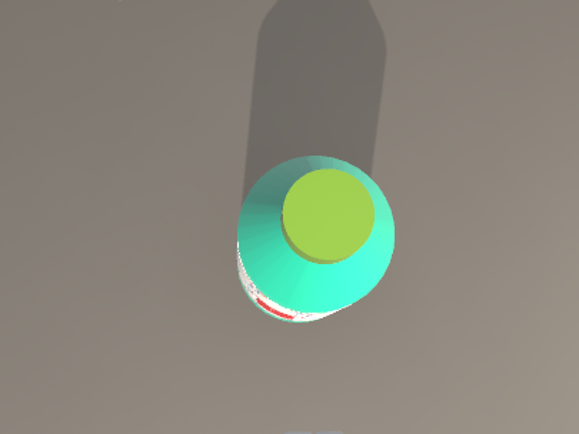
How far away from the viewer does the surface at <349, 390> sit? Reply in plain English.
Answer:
It's 39.6 centimetres away.
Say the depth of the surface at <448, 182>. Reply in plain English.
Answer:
41.6 centimetres, roughly.
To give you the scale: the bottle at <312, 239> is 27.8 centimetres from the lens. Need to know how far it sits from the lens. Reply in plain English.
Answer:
No need to estimate: it's 27.8 centimetres.
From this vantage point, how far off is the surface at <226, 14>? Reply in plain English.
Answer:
Depth: 43.3 centimetres.
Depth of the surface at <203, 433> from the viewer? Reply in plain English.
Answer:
The camera is 39.8 centimetres from the surface at <203, 433>.
